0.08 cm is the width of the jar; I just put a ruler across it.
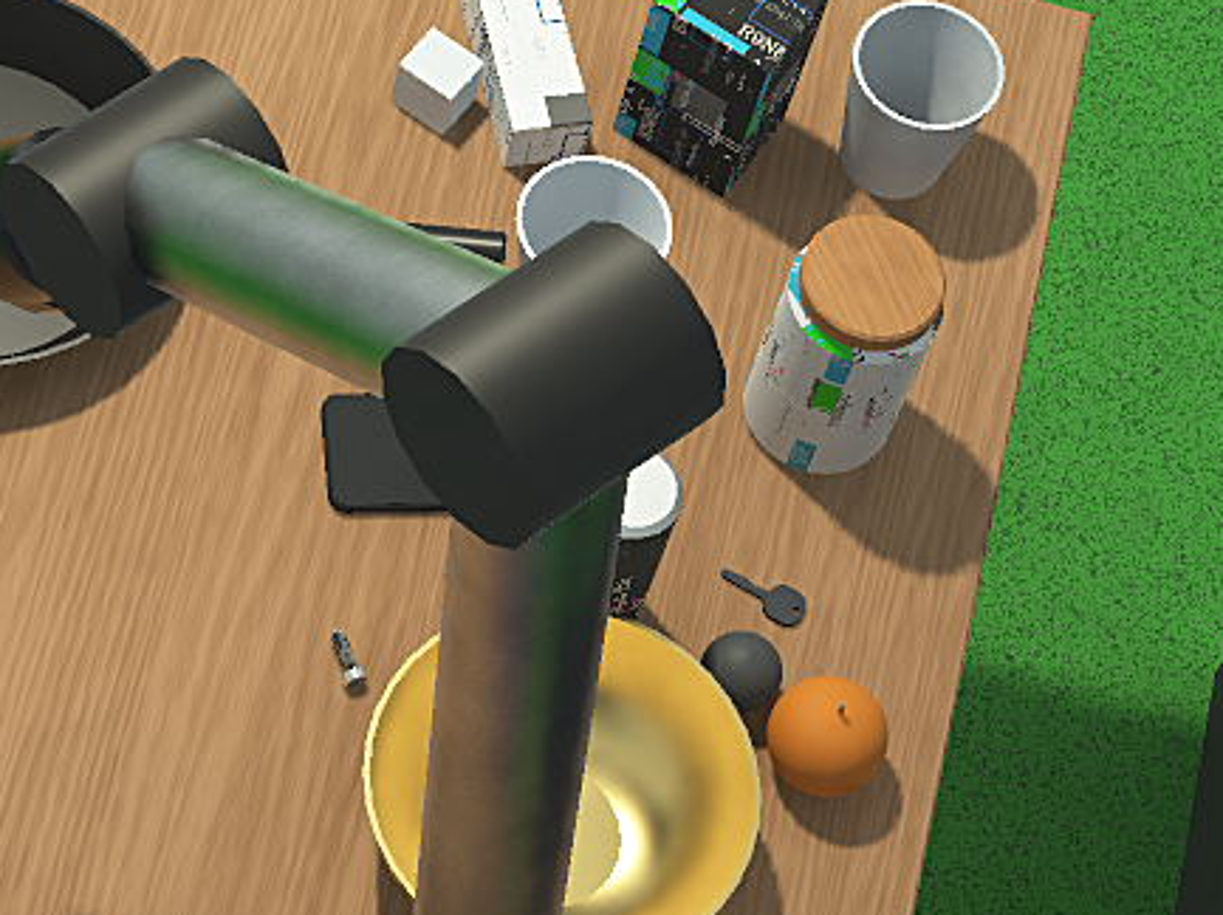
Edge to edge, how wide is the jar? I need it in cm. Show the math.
0.08 cm can't be right, so I'll go by the picture.
Distance from the camera ≈ 227.9 cm
Opposite edges: (775, 312), (913, 375)
Span in pixels = √((913 − 775)² + (375 − 312)²) = 152 px
Focal length ≈ 4490 px
Real span = distance from the camera × span in pixels ÷ focal length = 227.9 × 152 ÷ 4490 = 7.7 cm
